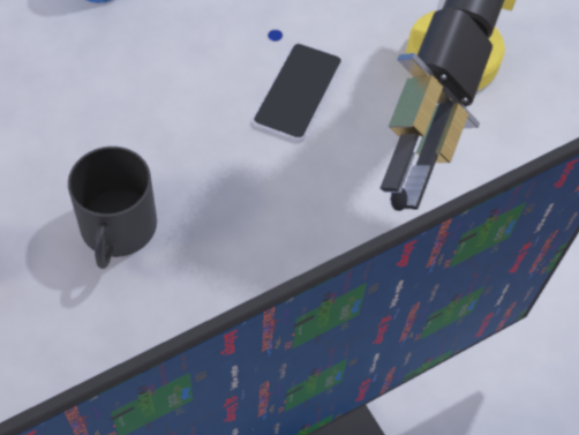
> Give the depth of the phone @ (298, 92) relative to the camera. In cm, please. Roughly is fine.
118 cm
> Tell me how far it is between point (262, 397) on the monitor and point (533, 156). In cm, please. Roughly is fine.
59 cm
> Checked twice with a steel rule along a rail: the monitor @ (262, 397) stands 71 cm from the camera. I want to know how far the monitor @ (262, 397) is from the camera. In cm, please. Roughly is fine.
71 cm
